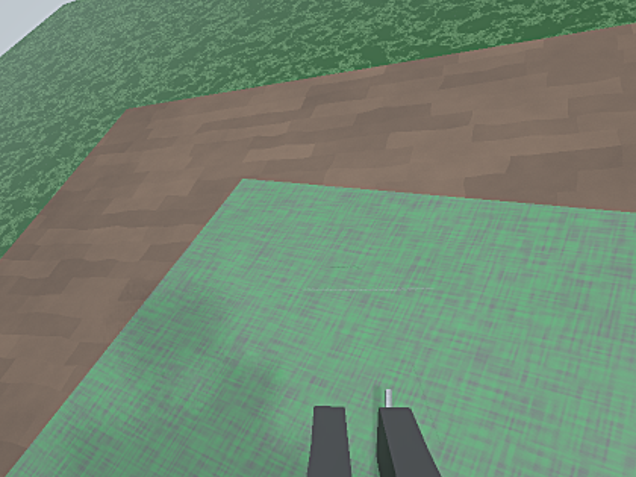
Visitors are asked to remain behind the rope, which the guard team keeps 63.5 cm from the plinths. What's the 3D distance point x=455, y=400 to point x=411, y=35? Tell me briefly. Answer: Looks like 239.6 cm.
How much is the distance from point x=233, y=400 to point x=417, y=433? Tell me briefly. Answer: About 18.6 cm, straight-line.
